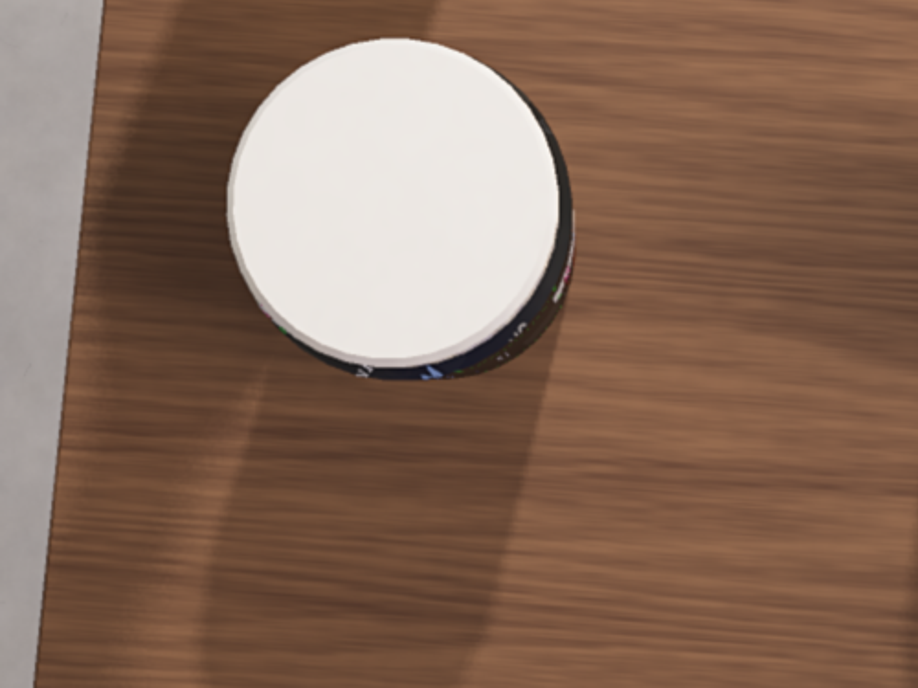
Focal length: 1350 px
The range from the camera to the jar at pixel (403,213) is 13 in.
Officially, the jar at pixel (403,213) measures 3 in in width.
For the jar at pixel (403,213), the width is 3 in.
